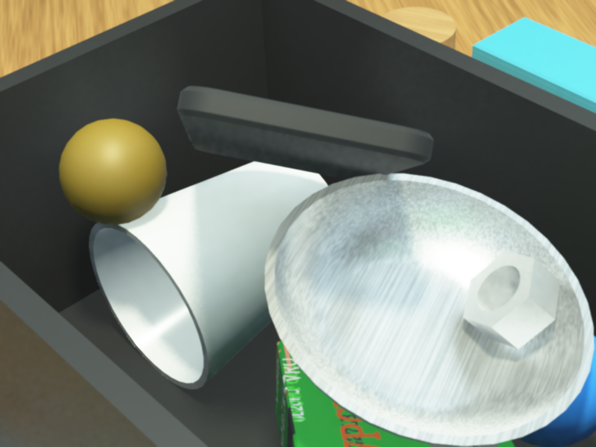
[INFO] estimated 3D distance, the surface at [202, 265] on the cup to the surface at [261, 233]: 3.1 cm
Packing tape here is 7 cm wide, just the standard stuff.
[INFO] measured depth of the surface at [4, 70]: 65.7 cm
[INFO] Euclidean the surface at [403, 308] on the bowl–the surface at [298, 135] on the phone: 9.1 cm
